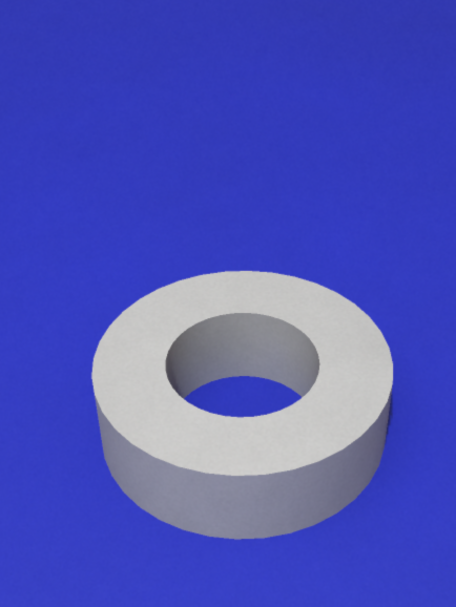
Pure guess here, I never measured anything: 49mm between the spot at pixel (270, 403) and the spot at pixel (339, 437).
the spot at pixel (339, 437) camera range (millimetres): 189
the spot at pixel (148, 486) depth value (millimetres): 194
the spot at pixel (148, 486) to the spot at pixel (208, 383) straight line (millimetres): 41
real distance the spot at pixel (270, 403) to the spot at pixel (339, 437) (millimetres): 36
